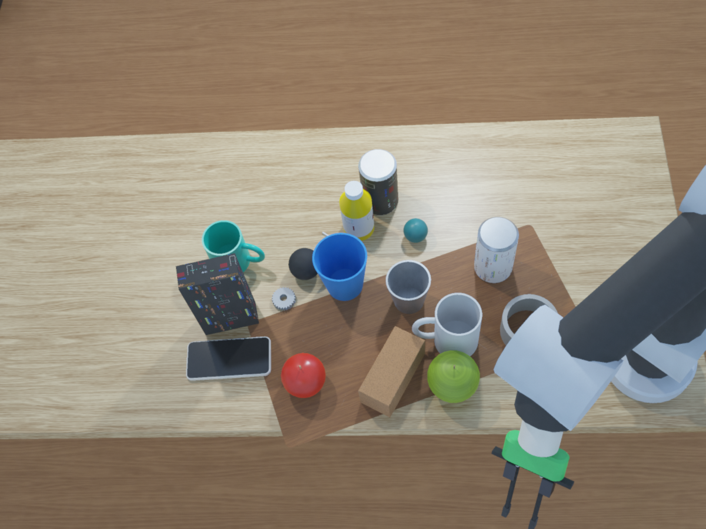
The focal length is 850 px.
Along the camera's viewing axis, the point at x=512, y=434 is 1130 millimetres out.
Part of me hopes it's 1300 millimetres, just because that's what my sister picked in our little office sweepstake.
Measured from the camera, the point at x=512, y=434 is 1130 millimetres away.
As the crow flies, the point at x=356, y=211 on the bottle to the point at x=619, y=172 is 499 millimetres.
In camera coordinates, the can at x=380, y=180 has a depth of 1439 millimetres.
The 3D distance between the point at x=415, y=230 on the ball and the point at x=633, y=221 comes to 390 millimetres.
